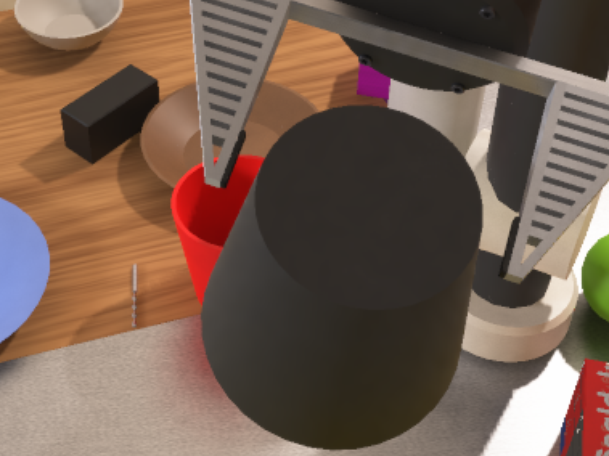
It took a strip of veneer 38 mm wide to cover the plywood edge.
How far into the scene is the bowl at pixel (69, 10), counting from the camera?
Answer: Around 998 mm
